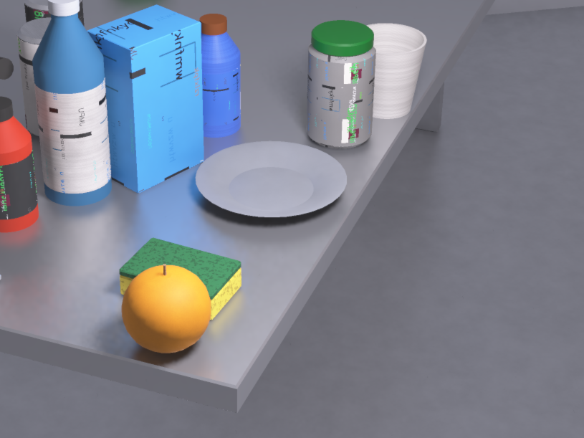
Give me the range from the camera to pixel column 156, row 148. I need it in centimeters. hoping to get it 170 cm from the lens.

136

